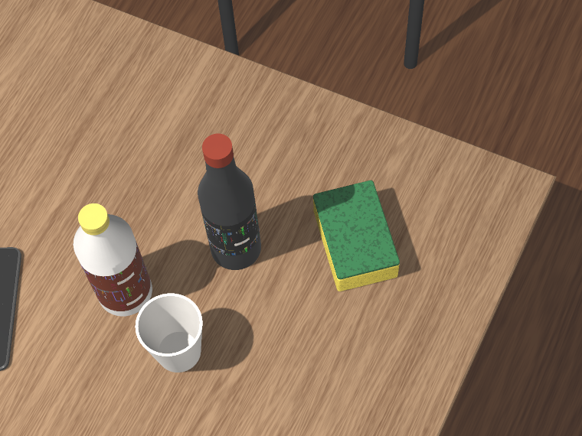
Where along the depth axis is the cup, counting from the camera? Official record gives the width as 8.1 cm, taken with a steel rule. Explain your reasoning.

True span = 8.1 cm (given)
Edges: (146, 302), (199, 355)
Span in pixels = sqrt((199 - 146)^2 + (355 - 302)^2) = 75 px
Focal length: about 1110 px
Distance from the camera = focal length * true span / span in pixels = 1110 * 8.1 / 75 = 119.9 cm
